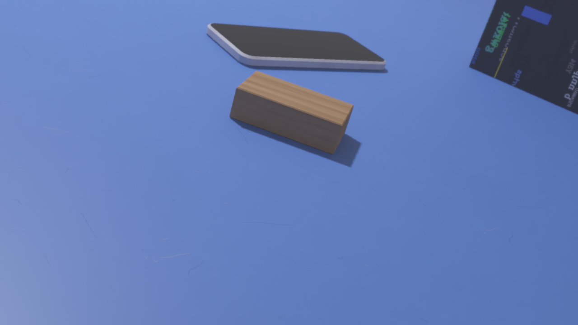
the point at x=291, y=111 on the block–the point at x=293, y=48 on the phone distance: 0.156 m.
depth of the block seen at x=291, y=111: 0.387 m.
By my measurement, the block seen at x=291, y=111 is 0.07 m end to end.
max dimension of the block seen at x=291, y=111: 0.07 m.
